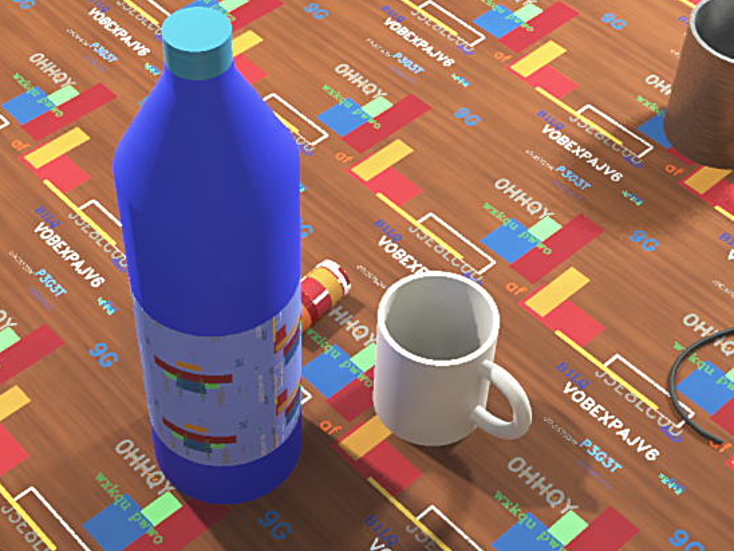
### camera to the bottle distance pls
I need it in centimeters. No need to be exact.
Approx. 65 cm.

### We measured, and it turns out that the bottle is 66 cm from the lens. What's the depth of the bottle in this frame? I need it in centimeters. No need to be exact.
66 cm.

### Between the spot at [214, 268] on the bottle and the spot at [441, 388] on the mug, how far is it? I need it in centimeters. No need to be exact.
Approx. 20 cm.

